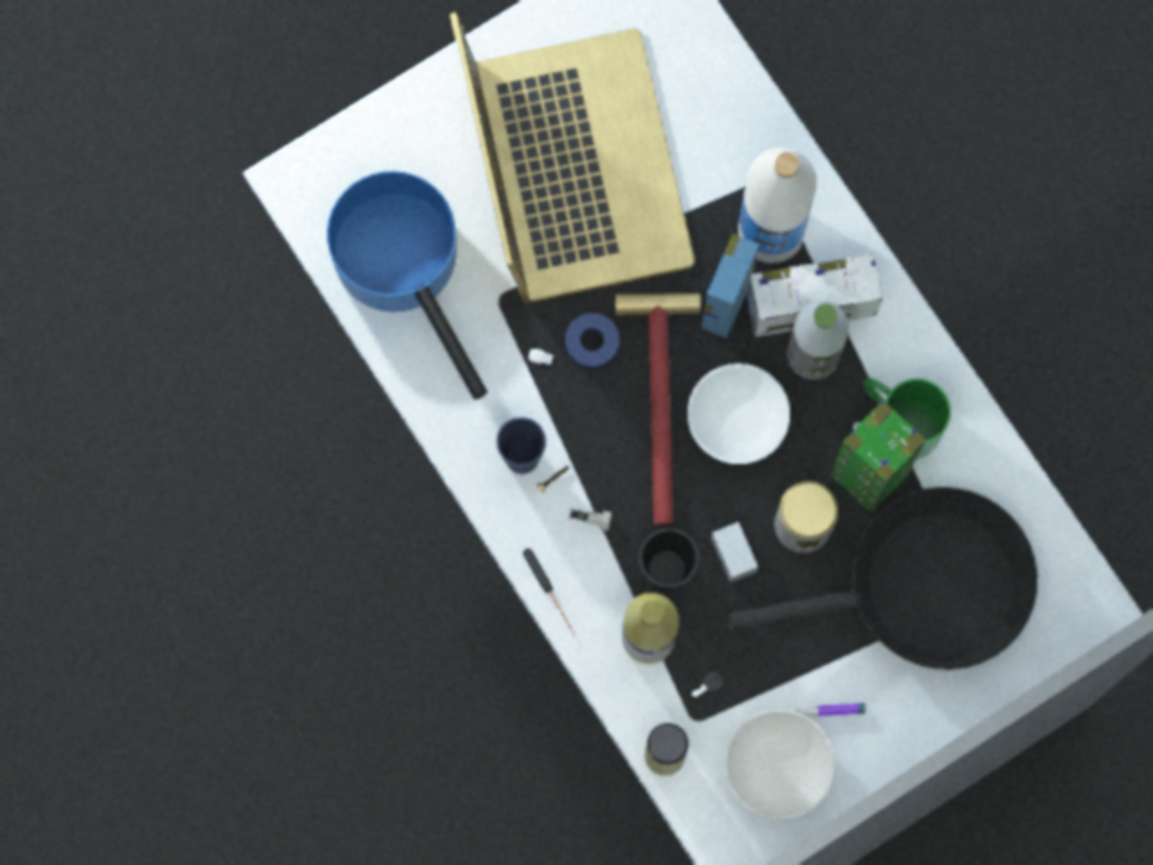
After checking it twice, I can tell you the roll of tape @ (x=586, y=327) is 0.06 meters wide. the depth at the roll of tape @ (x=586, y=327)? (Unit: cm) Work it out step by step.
Actual size = 6.0 cm (your figure)
Opposite edges: (566, 341), (618, 341)
Size in the image = 618 - 566 = 52 px
Focal length ~ 3400 px
Depth = focal length * actual size / size in the image = 3400 * 6.0 / 52 = 392.3 cm
